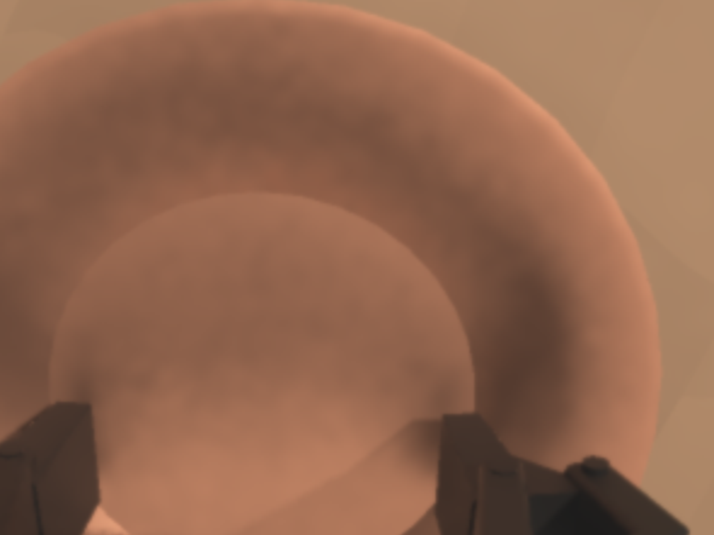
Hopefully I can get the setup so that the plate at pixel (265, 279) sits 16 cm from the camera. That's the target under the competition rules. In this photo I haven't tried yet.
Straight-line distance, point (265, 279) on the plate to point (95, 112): 4.3 cm.
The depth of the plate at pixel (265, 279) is 13.8 cm.
